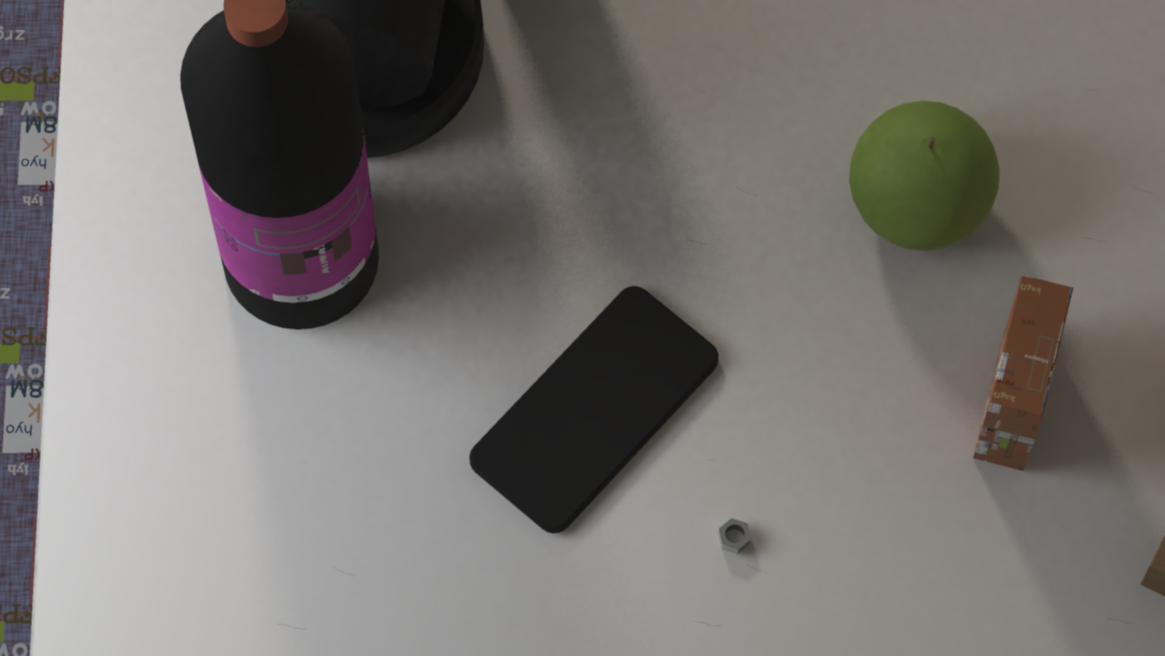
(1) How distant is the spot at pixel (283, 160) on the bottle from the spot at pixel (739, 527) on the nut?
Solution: around 0.34 m
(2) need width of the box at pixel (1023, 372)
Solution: around 0.03 m
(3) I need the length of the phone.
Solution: around 0.14 m
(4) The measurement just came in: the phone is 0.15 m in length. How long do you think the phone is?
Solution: 0.15 m
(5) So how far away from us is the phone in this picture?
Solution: around 2.05 m
